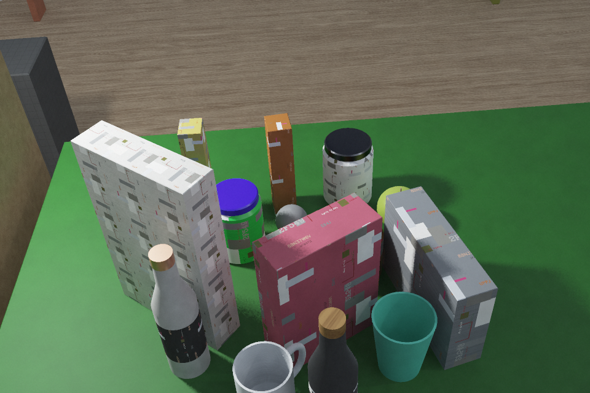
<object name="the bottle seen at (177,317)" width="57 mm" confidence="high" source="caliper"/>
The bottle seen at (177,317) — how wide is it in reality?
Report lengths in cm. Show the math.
True size = 5.7 cm (given)
There's nothing to calculate: the width is 5.7 cm.
